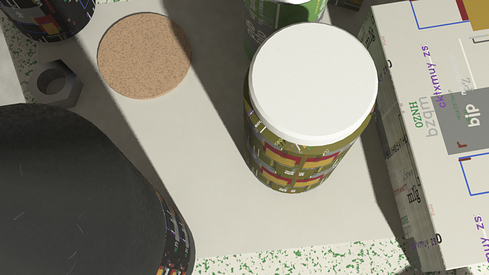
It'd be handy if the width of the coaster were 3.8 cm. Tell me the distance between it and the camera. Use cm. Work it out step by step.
Real size ≈ 8.5 cm
Edge pixels: (100, 71), (189, 41)
Apparent size = √((189 − 100)² + (71 − 41)²) = 94 px
Focal length ≈ 490 px
Depth = focal length × real size / apparent size = 490 × 8.5 / 94 = 44.3 cm
